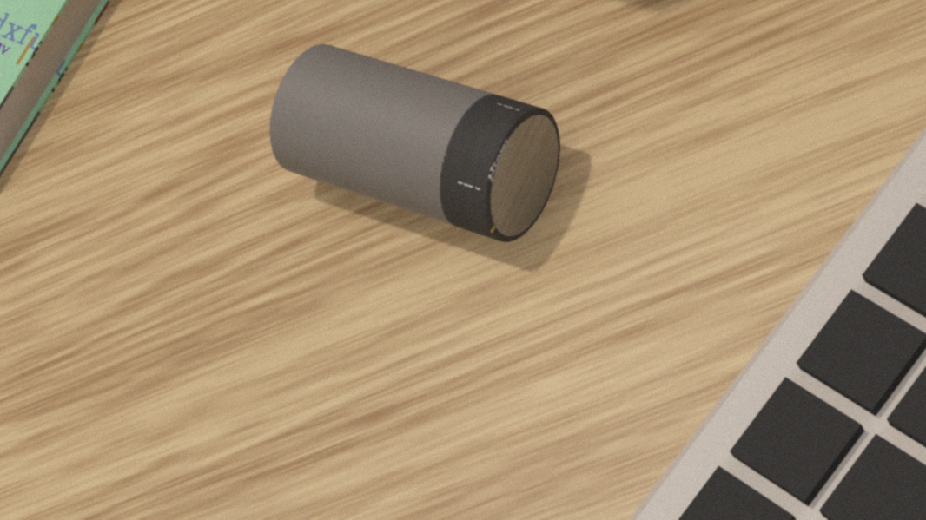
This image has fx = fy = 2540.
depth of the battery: 0.47 metres.
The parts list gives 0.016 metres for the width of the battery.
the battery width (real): 0.016 metres.
